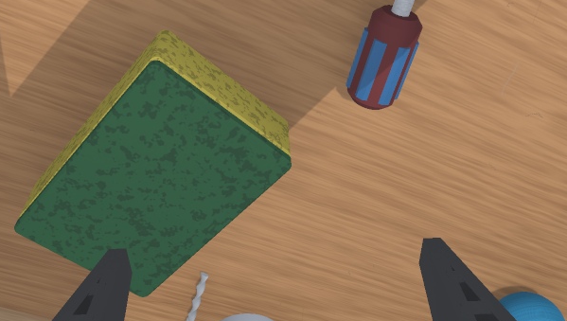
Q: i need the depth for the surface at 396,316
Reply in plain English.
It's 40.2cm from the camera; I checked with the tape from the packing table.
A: Based on your figure, 40.2cm.
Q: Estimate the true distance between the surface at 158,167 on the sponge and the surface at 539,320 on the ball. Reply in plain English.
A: Straight line: 25.2cm.
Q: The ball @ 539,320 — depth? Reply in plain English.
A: It's 35.6cm away.
